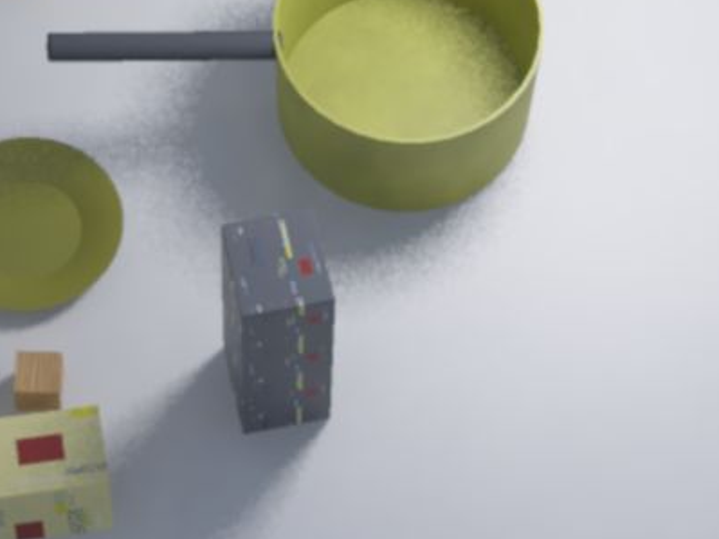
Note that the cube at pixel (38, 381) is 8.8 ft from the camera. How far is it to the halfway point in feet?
4.4 ft.

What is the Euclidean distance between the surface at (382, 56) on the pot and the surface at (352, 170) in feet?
0.5 ft.

